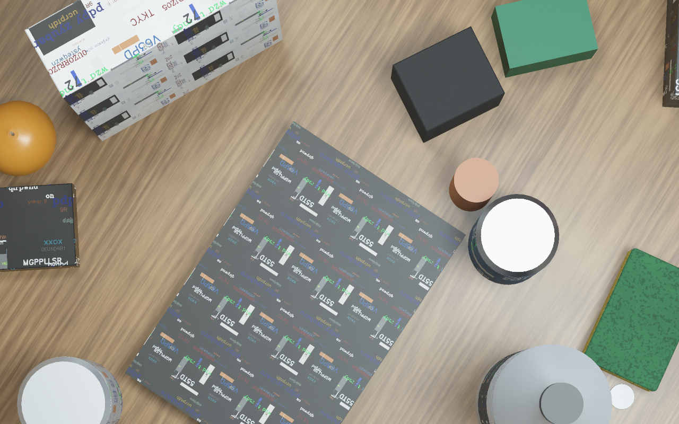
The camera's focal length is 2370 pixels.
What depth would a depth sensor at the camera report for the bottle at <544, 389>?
1.69 m
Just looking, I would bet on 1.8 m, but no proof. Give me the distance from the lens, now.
1.69 m
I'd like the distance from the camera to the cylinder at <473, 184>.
1.9 m
